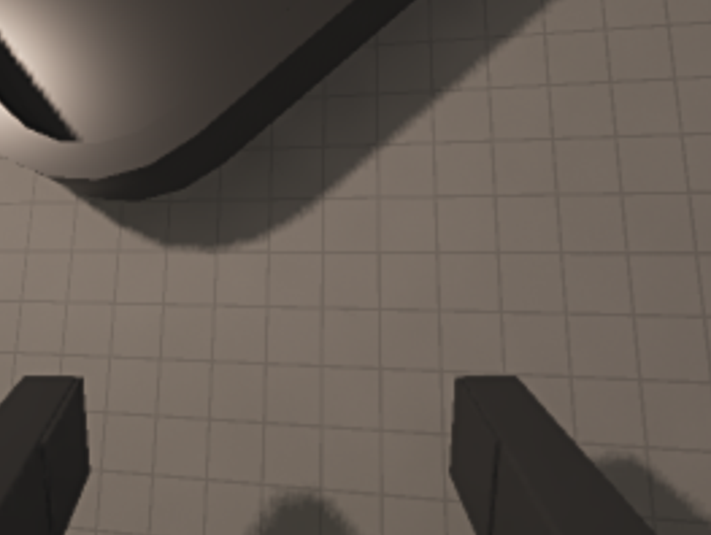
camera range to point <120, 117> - 14.6cm
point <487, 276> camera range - 14cm
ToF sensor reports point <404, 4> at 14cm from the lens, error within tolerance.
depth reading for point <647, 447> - 13.1cm
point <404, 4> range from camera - 14cm
